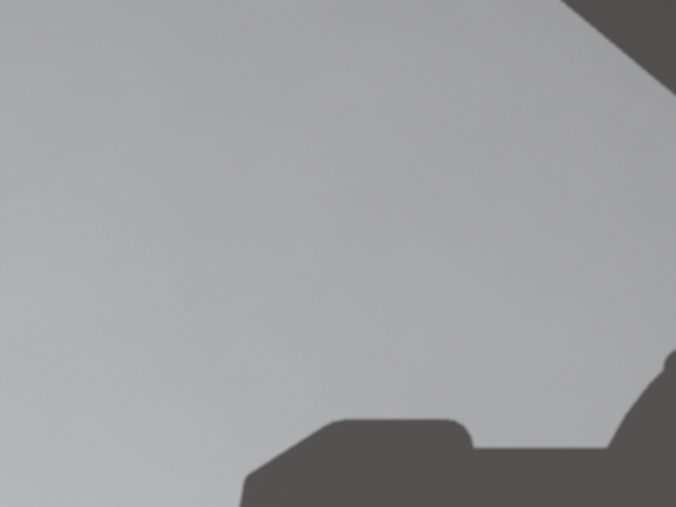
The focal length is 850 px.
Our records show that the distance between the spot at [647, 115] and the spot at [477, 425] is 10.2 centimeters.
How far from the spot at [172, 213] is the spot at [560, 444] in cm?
12.2
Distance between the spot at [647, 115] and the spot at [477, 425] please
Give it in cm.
10.2
